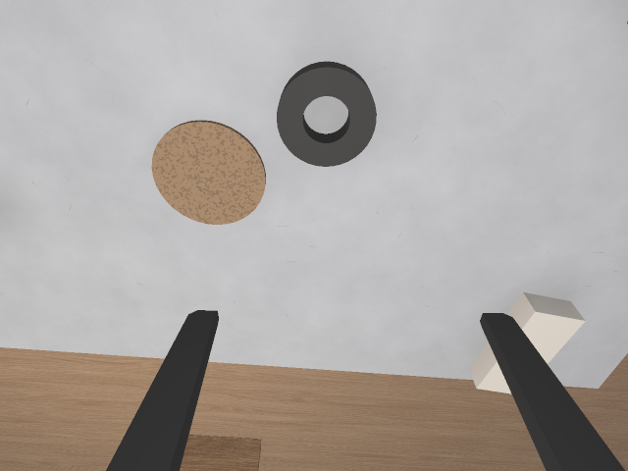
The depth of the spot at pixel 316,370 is 192 centimetres.
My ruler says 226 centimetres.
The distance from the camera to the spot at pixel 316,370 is 226 centimetres.
